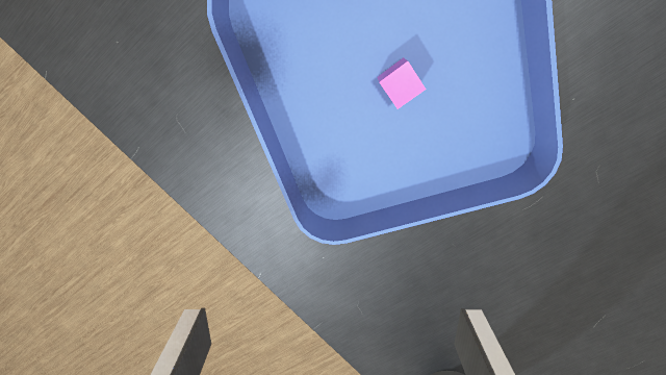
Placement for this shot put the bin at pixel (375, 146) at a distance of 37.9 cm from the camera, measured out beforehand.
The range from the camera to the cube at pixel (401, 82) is 32.2 cm.
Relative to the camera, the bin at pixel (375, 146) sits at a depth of 37.9 cm.
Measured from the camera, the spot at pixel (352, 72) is 34.8 cm away.
